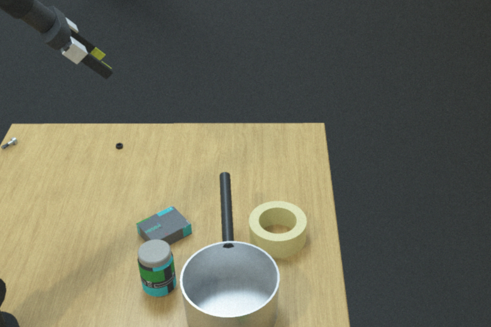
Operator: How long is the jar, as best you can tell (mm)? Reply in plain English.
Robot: The overall length of the jar works out to 105 mm.
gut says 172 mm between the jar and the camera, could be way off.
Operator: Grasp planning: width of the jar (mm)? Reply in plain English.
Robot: In reality, the jar is 61 mm wide.
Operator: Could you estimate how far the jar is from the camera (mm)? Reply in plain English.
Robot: The jar sits 1114 mm from the camera.
